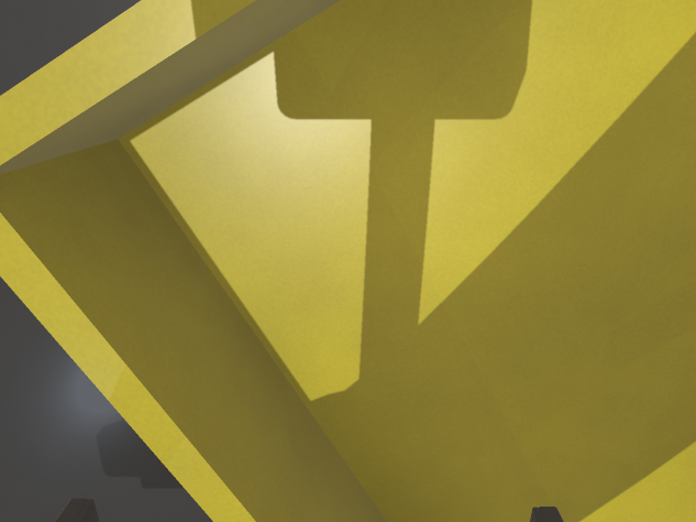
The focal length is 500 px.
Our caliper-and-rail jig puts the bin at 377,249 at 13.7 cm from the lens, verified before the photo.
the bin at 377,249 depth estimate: 13.7 cm
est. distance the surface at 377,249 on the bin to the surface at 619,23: 7.9 cm
